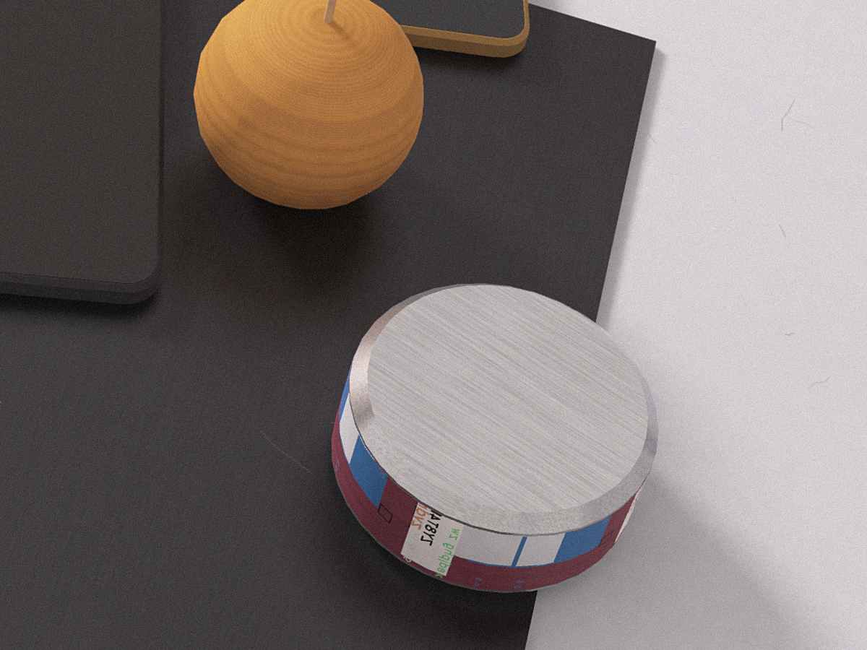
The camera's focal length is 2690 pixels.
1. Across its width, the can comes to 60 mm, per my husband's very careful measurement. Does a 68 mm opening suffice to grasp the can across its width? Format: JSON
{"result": true}
